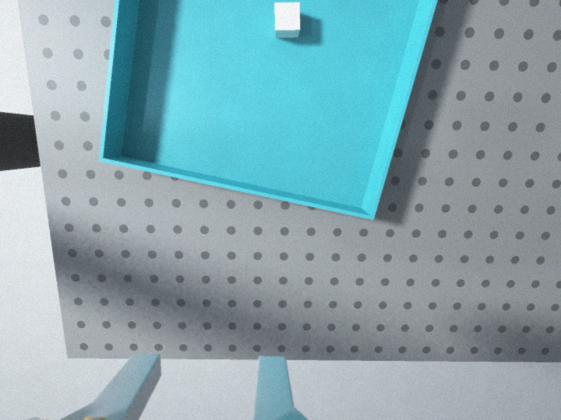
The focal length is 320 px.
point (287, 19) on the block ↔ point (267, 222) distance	168 millimeters
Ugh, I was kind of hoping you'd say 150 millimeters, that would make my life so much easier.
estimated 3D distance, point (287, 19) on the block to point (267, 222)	168 millimeters
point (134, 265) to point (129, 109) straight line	145 millimeters
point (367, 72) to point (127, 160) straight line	216 millimeters
